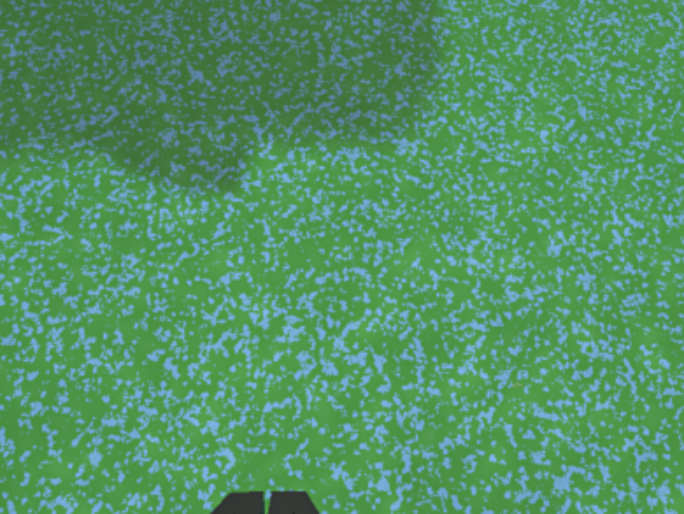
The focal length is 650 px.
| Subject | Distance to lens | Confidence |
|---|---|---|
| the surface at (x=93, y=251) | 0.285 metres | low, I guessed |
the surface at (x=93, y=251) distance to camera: 0.174 metres
